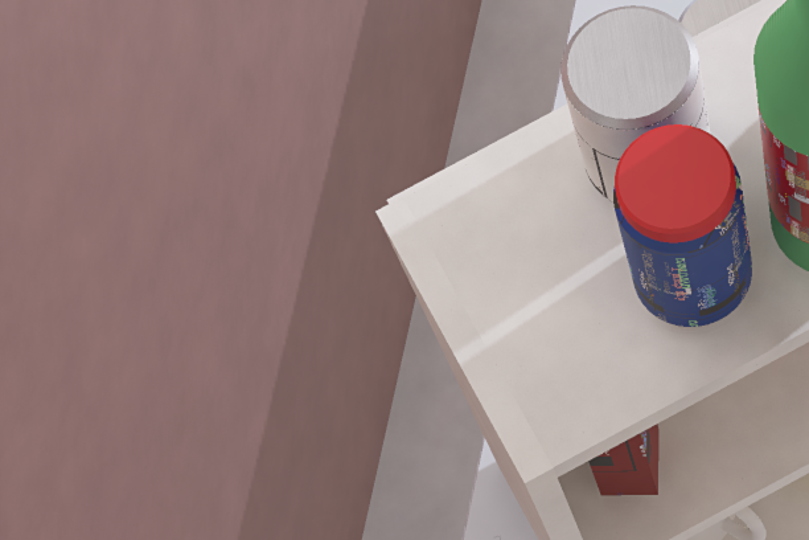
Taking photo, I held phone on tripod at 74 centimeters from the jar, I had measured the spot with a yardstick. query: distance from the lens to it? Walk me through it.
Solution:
Depth = 74.0 cm (your figure)
No estimate is needed, so the answer is 74.0 cm.
